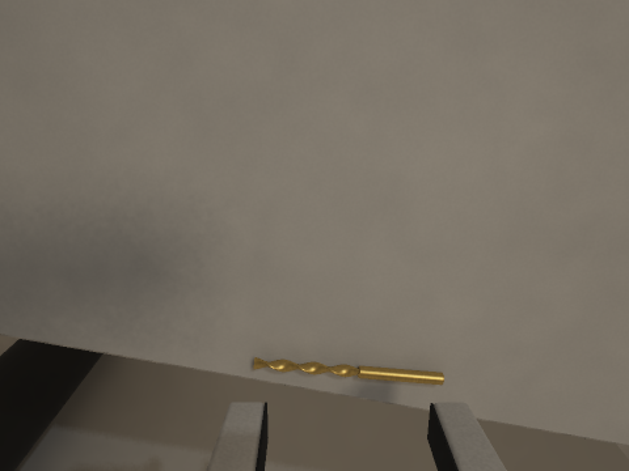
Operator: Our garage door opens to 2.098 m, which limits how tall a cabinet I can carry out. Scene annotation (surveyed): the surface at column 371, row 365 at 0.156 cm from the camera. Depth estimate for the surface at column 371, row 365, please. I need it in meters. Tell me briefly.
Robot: That 0.156 cm doesn't fit this picture. I'd estimate 0.156 m.
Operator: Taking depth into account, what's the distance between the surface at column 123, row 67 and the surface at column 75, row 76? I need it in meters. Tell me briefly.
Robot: Around 0.013 m.
